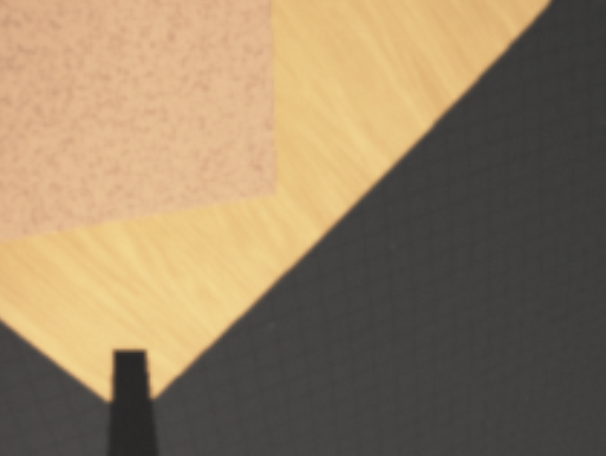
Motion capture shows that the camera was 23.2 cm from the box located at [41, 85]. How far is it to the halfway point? 11.6 cm
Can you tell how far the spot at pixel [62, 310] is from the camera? 32.9 cm
